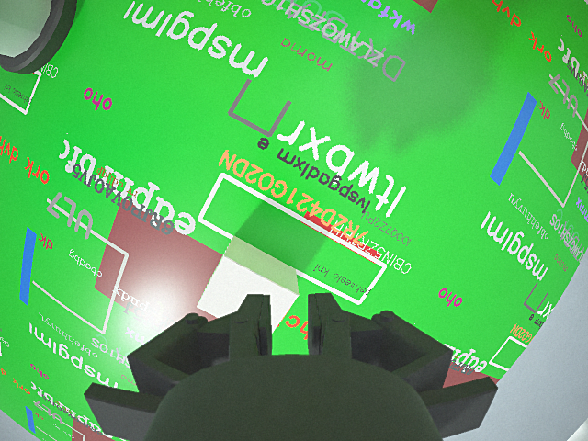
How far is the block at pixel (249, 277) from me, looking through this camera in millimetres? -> Approximately 167 mm
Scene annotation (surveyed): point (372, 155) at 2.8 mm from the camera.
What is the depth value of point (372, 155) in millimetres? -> It looks closer to 192 mm, so I'd double-check that 2.8 mm.
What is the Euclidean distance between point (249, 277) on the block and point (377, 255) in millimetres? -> Approximately 96 mm
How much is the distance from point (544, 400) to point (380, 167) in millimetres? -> Approximately 2729 mm
